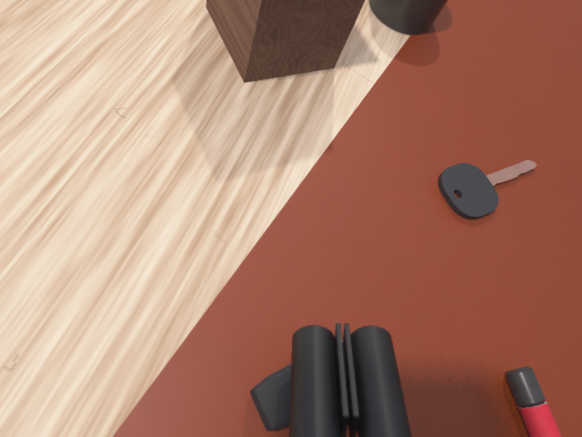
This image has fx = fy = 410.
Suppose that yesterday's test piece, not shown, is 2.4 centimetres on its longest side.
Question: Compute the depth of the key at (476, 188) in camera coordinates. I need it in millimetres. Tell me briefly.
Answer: It's roughly 178 mm from the lens.

